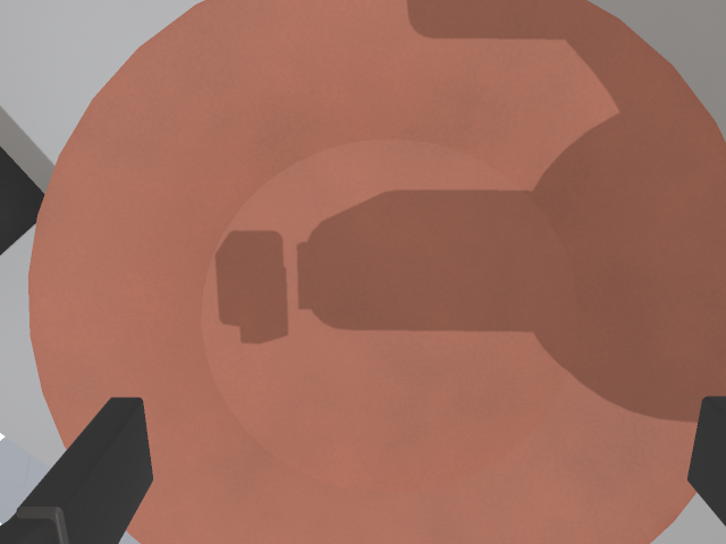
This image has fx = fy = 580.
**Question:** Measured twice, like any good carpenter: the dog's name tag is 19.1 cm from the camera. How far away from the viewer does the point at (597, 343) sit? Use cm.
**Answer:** around 15.5 cm

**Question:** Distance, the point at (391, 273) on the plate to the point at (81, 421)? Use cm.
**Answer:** around 9.2 cm

